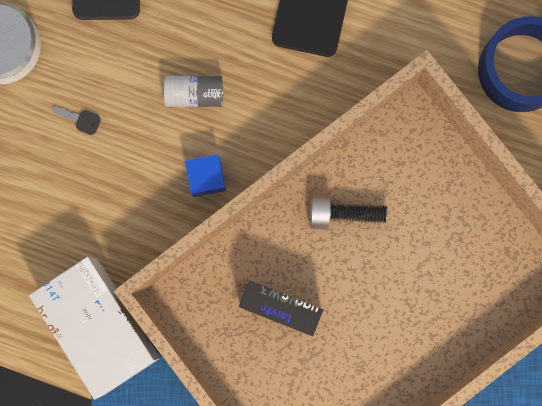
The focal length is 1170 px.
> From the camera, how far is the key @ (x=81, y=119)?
126 centimeters.
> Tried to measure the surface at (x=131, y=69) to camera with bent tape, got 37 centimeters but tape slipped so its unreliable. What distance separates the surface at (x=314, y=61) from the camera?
127 centimeters.
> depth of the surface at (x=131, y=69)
127 centimeters.
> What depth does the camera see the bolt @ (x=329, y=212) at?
121 centimeters.
